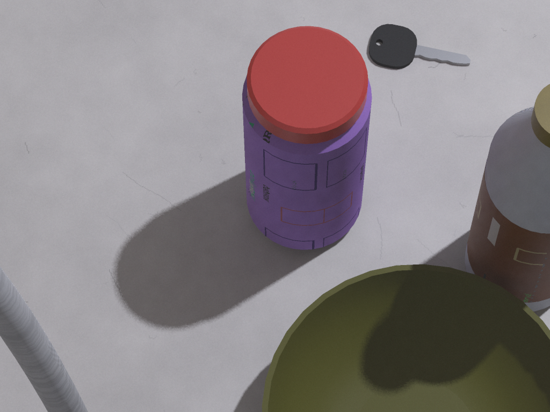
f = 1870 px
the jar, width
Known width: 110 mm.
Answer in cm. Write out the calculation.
Real size = 11.0 cm (your figure)
No estimate is needed, so the answer is 11.0 cm.
